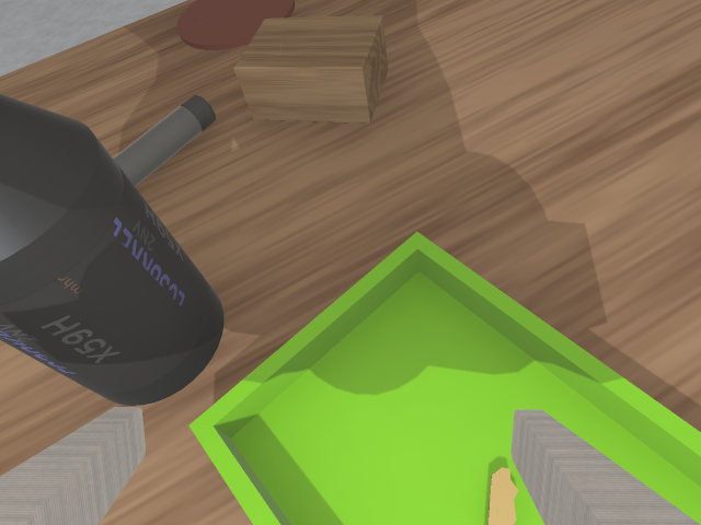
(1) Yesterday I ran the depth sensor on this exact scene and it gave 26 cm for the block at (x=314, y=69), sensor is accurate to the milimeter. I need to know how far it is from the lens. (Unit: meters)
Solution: 0.26 m.
